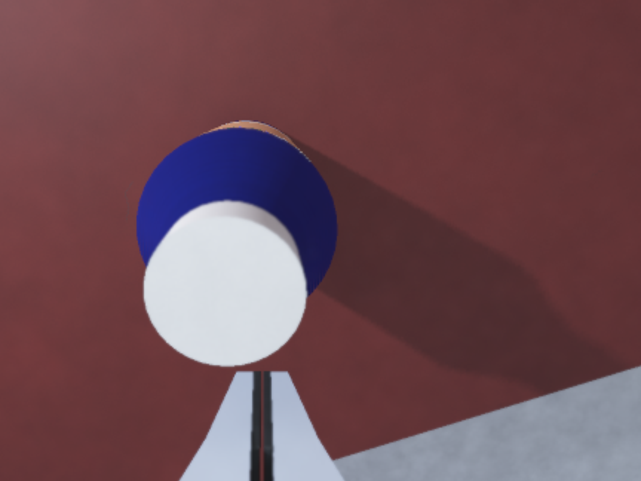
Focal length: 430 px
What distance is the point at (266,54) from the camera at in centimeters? Roughly 19 cm.
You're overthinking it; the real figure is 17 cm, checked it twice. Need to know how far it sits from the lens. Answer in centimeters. 17 cm.
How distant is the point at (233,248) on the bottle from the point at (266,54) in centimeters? Roughly 13 cm.
